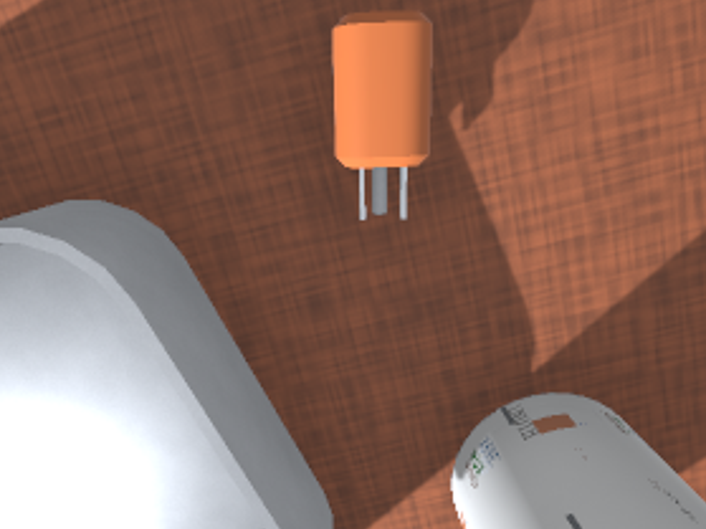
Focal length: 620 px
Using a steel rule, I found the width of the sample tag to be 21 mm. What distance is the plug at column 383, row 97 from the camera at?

183 mm

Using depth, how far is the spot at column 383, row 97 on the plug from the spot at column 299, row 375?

105 mm

